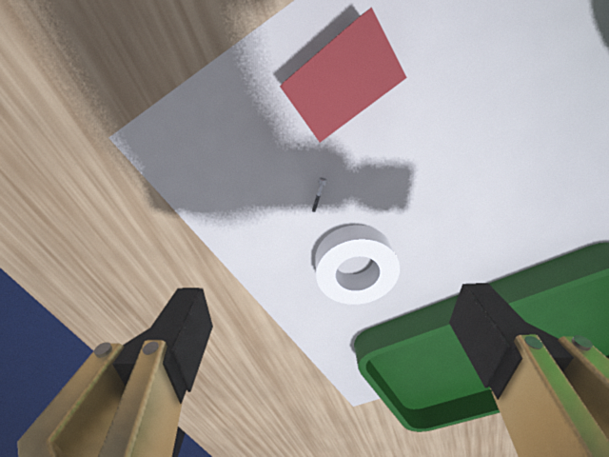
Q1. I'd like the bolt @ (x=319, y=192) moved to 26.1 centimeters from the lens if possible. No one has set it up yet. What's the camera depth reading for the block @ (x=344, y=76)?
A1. It's 13.3 centimeters away.

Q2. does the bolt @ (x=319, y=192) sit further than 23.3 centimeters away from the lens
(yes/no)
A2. no

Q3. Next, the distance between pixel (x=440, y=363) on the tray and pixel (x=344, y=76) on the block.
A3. Around 28 centimeters, point to point.

